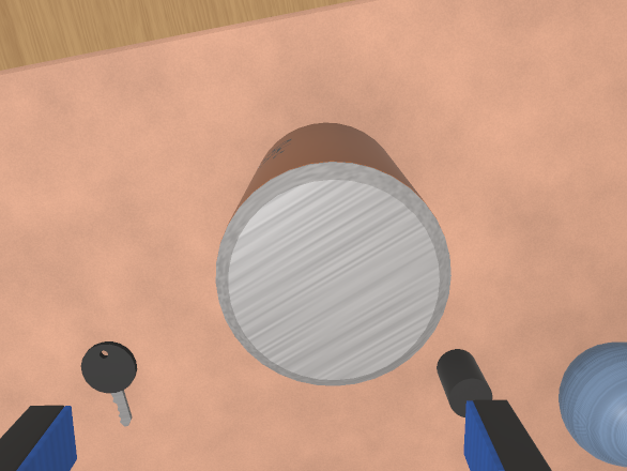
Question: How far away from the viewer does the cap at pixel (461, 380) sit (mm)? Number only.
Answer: 286

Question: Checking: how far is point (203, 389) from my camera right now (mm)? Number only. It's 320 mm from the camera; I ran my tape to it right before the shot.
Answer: 320

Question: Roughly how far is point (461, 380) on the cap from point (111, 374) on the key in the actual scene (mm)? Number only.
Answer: 164

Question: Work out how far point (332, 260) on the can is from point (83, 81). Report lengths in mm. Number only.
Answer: 166

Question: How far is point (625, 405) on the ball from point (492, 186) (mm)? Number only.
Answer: 108

